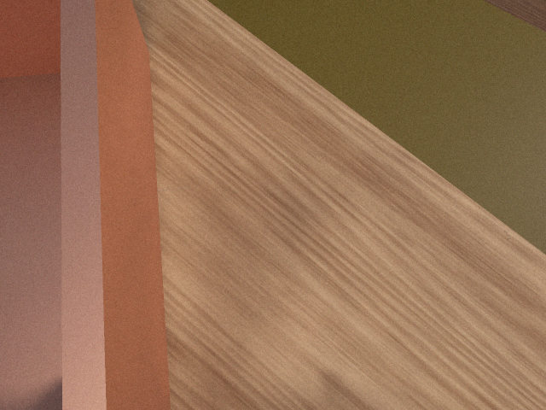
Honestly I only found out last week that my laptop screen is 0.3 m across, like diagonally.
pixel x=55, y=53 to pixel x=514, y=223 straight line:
0.173 m
